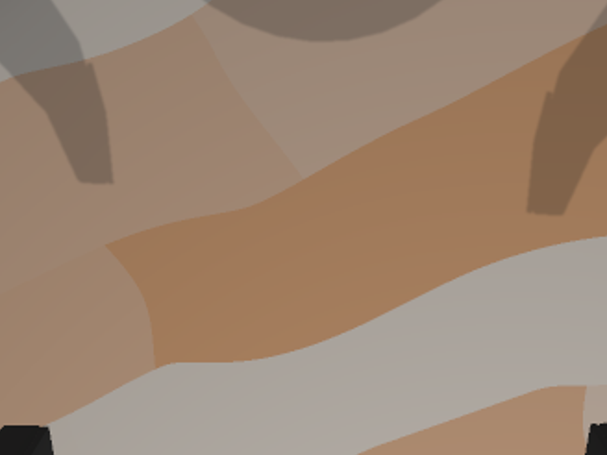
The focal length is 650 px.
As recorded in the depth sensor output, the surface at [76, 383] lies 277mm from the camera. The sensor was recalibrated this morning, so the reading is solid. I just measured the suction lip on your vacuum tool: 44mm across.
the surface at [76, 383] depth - 277mm
